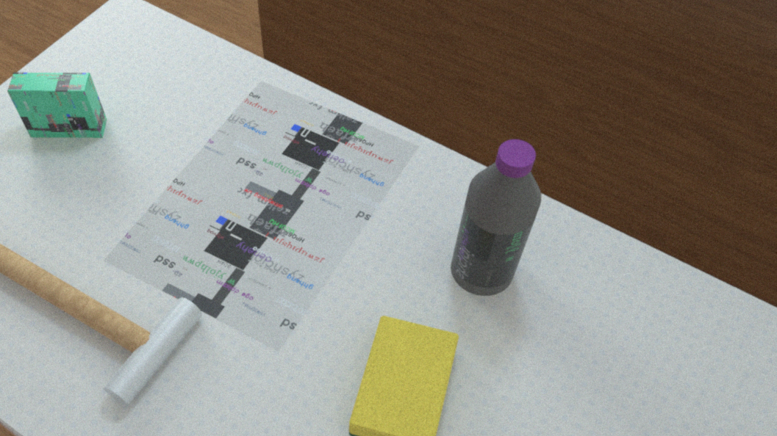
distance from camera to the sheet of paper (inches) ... 31.1
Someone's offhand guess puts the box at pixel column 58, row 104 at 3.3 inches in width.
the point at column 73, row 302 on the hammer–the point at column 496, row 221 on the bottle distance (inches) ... 15.6
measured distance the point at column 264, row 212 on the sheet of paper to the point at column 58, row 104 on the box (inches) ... 9.9
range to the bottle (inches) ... 25
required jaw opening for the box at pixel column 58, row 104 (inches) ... 3.5
